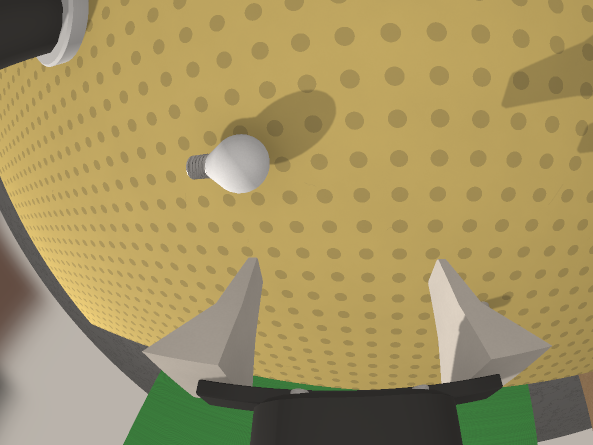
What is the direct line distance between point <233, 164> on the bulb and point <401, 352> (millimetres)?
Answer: About 260 millimeters.
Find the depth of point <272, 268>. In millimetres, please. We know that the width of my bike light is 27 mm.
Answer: About 254 millimeters.
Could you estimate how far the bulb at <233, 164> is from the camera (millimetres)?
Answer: About 162 millimeters.
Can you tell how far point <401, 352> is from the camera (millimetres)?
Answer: About 281 millimeters.
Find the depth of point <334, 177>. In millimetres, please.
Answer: About 188 millimeters.
